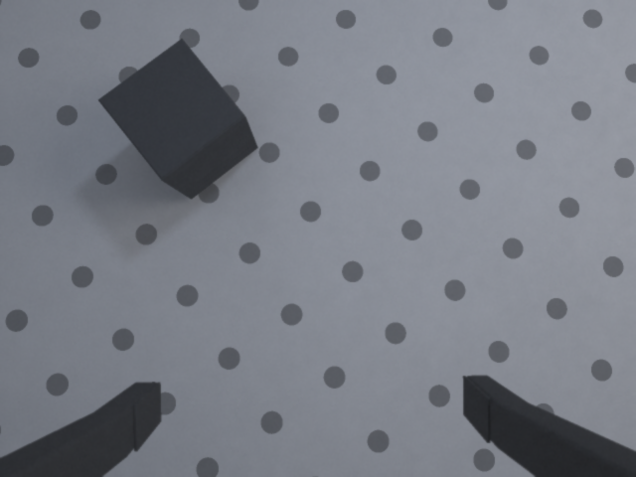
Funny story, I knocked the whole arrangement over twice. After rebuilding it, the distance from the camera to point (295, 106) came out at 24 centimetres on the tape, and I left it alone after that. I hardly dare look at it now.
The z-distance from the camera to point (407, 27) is 25 centimetres.
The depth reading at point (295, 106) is 24 centimetres.
